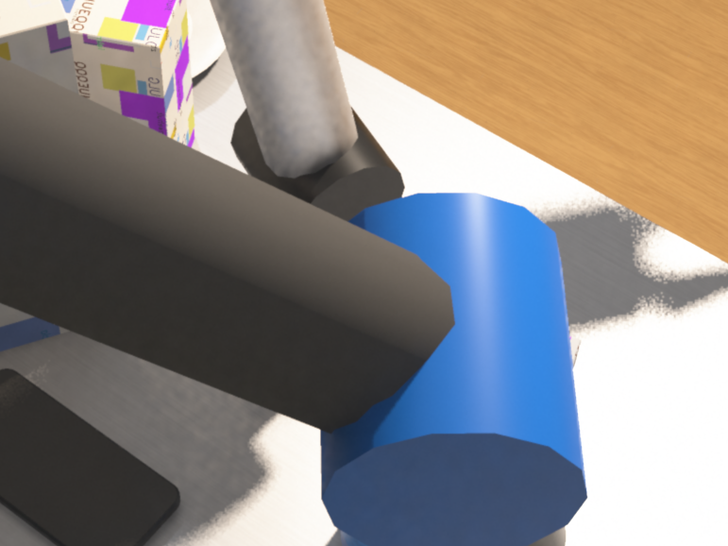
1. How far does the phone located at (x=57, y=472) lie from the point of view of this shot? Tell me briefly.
1.123 m, roughly.
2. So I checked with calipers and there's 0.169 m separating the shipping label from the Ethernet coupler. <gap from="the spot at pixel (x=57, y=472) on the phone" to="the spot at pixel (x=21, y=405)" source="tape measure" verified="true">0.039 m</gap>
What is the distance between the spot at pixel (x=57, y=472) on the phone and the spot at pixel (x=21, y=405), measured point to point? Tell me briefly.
It's 0.039 m.
